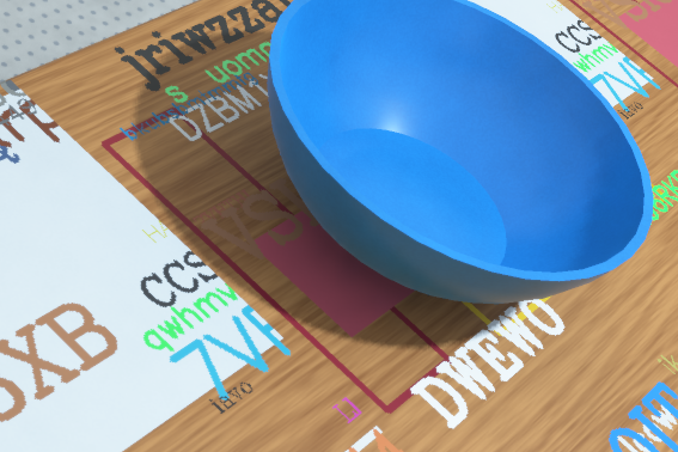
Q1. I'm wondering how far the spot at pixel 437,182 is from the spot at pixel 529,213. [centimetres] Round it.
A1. 3 cm

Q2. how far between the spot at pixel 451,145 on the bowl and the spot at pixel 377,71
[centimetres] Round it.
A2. 3 cm

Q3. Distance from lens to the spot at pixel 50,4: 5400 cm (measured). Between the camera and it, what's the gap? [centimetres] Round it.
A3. About 150 cm, going by the photo. Is 5400 cm a typo?

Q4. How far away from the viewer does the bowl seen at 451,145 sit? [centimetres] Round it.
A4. 51 cm

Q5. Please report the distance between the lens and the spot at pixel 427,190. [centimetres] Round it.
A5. 49 cm

